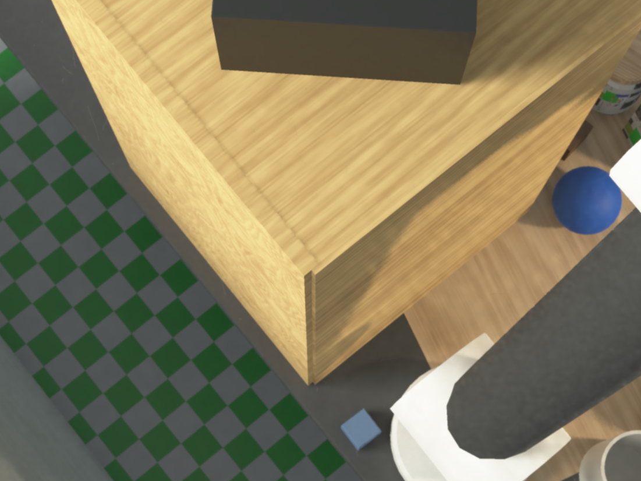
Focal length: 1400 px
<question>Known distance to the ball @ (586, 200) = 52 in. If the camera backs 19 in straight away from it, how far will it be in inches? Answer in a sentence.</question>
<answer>That would be 71 in.</answer>
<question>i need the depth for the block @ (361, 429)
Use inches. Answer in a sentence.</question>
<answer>That's 51.6 in.</answer>
